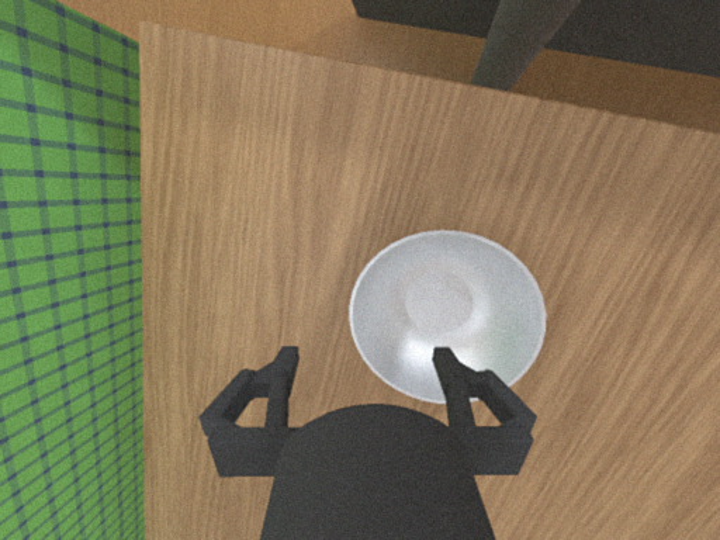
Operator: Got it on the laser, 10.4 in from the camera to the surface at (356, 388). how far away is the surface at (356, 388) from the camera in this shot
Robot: 10.4 in.
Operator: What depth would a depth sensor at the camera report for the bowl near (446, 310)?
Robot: 8.7 in.
